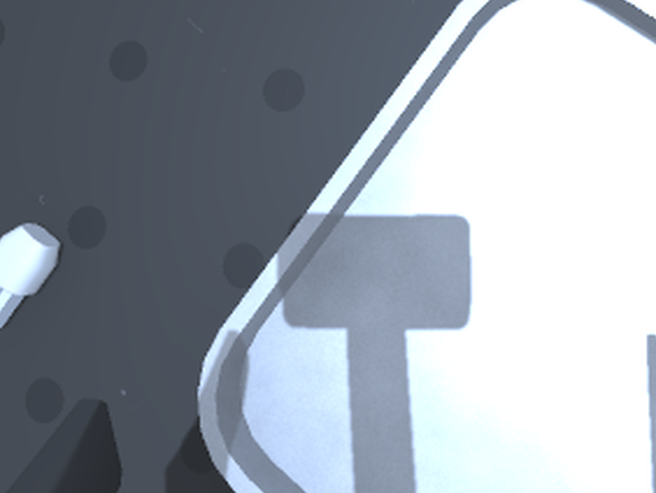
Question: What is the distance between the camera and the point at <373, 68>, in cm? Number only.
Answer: 21.7

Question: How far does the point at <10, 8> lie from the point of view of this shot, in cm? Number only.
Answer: 25.5

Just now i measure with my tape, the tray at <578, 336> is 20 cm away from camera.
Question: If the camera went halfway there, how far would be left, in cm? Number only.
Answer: 10

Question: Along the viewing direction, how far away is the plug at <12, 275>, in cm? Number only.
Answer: 24.1

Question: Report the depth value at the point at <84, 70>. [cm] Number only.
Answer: 24.8

